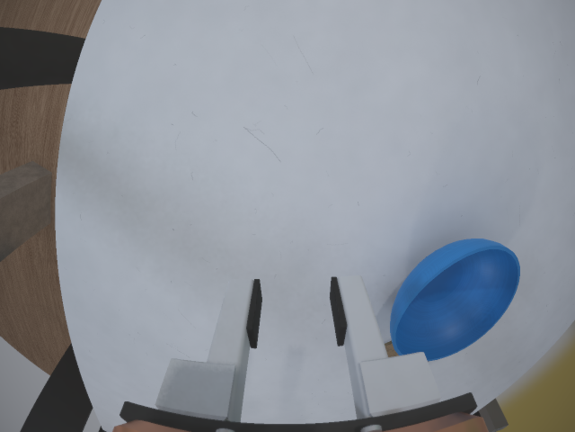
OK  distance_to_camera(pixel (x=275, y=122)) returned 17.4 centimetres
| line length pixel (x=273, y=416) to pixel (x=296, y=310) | 27.7 centimetres |
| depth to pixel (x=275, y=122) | 17.4 centimetres |
